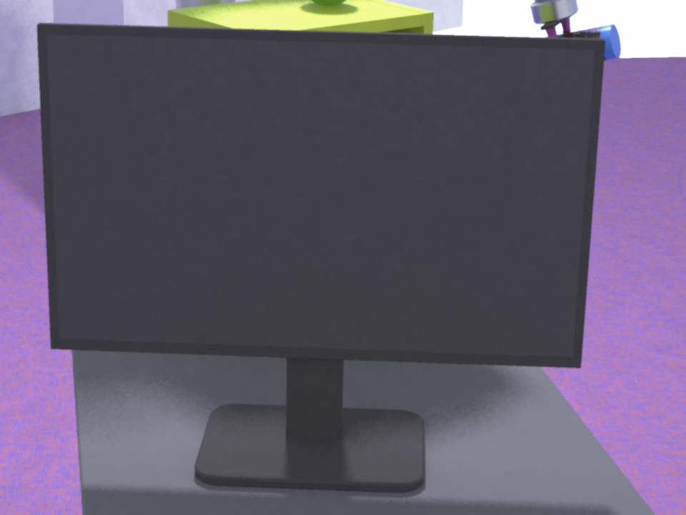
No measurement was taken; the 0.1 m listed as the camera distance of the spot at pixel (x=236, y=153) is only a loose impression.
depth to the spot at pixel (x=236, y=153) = 1.46 m.
